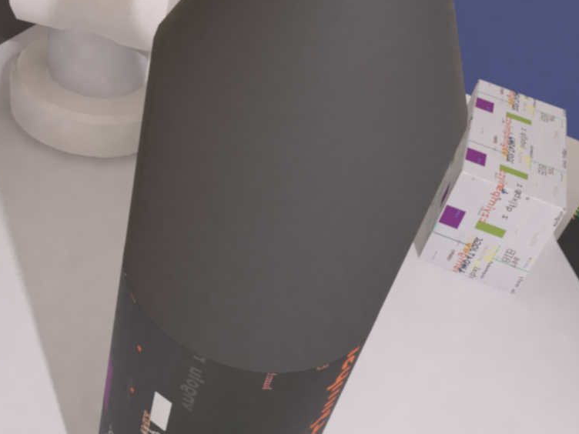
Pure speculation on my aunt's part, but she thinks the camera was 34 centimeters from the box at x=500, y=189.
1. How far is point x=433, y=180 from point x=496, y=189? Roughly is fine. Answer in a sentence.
It's about 29 centimeters.
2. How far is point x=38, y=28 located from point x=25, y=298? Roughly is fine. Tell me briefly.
Somewhere around 29 centimeters.
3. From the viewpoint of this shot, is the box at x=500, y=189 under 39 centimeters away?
nope
